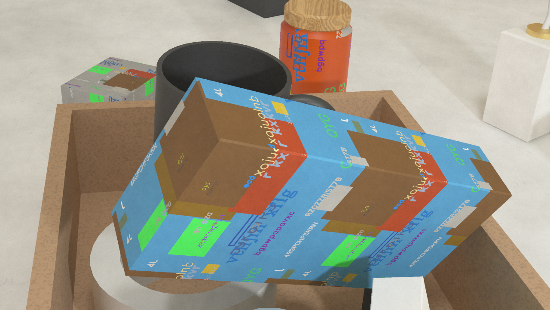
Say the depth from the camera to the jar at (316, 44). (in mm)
631

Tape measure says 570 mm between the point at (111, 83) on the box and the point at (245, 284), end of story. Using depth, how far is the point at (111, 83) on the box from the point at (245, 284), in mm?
570

